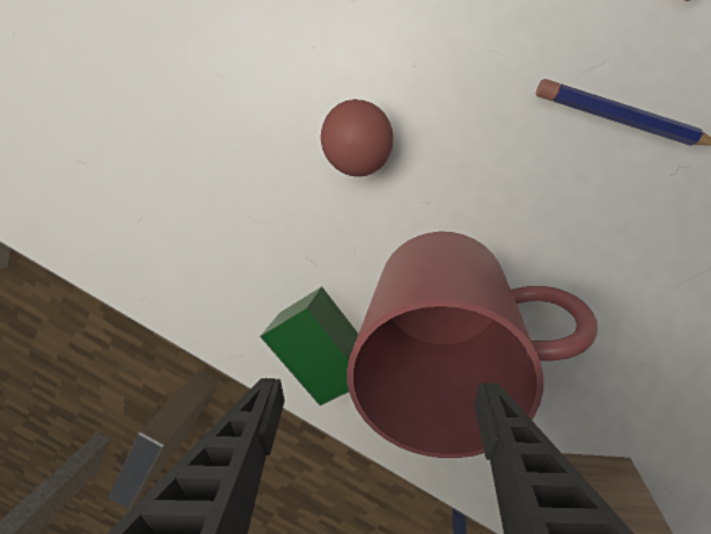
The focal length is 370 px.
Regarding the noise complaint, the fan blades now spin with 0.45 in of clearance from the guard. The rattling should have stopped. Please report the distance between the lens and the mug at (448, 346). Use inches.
10.9 in.

